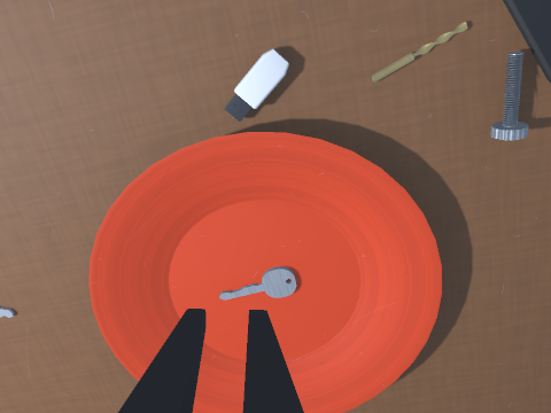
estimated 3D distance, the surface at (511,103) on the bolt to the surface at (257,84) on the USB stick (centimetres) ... 14.3
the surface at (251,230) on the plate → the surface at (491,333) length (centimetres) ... 19.5
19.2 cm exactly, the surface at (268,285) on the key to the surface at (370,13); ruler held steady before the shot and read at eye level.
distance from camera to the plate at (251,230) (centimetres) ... 33.1
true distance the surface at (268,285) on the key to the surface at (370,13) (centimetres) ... 19.2
